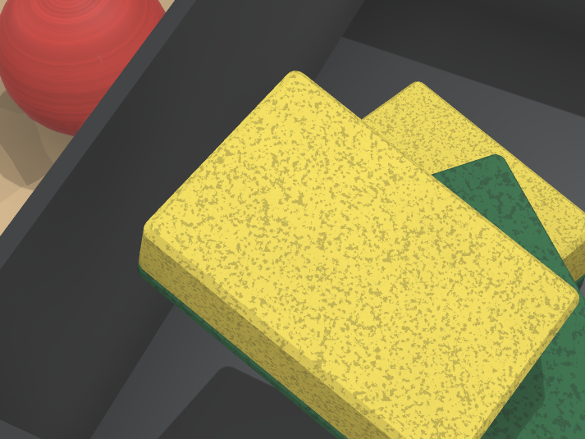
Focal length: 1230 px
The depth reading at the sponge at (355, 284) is 0.328 m.
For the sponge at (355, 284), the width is 0.074 m.
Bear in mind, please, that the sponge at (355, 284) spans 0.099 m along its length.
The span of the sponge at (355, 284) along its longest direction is 0.099 m.
